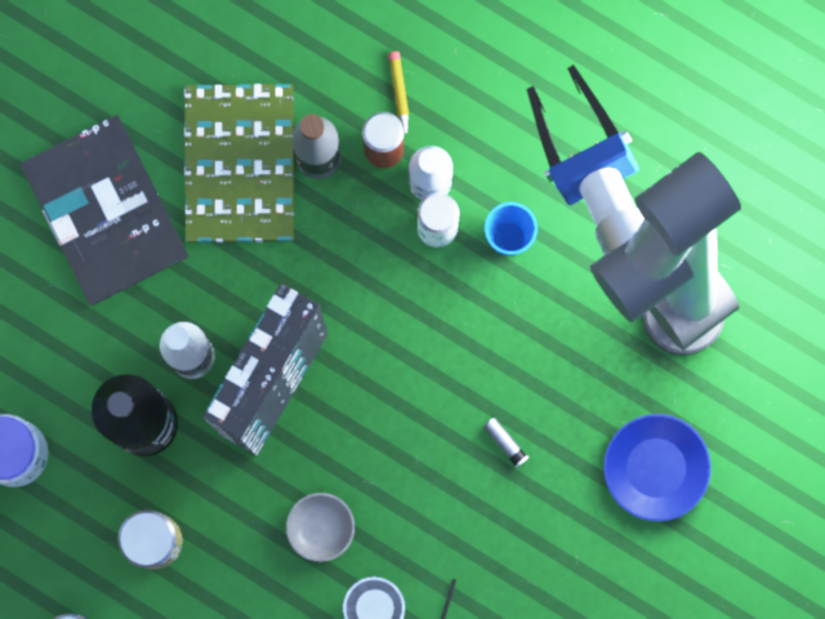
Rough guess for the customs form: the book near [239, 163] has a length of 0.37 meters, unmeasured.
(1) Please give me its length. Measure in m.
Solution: 0.21
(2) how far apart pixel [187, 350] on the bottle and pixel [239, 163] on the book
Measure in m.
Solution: 0.33
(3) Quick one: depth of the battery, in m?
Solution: 3.55
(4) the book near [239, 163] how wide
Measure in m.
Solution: 0.14
